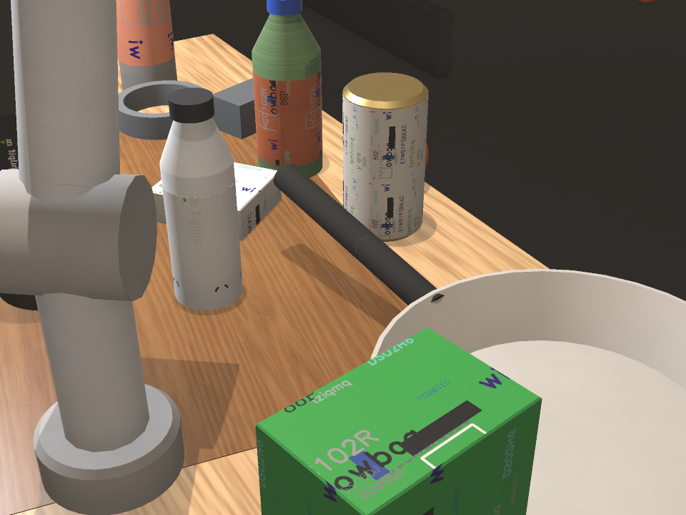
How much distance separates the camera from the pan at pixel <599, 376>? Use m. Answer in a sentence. The pan at pixel <599, 376> sits 0.628 m from the camera.
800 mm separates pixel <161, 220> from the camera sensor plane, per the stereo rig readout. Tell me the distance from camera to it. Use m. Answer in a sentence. Seen from the camera, pixel <161, 220> lies at a depth of 0.8 m.
